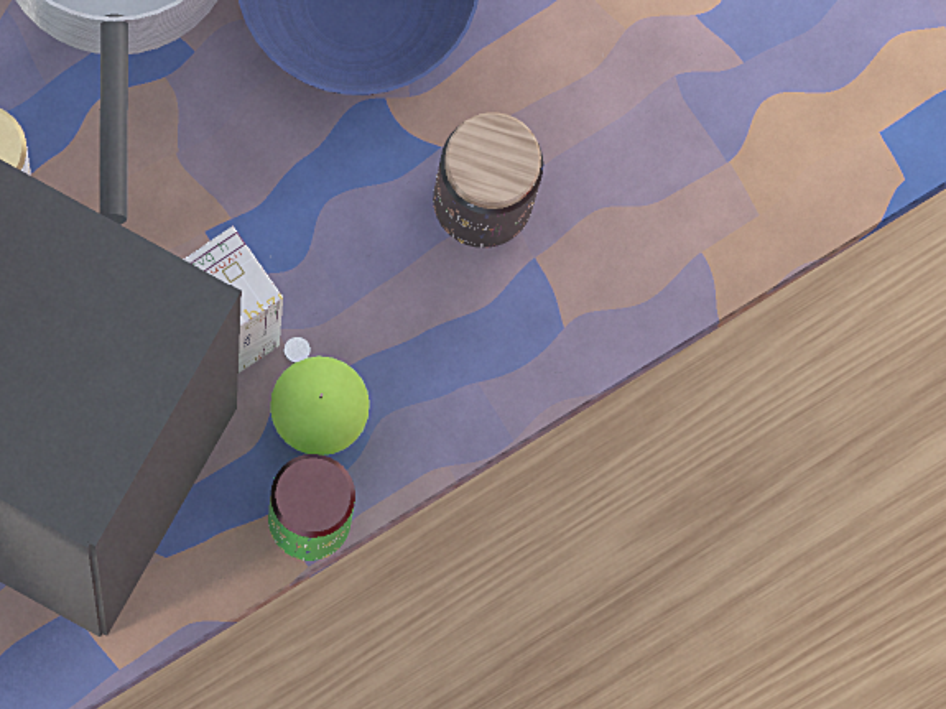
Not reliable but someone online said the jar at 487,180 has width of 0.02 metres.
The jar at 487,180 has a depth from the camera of 3.78 metres.
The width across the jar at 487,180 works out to 0.08 metres.
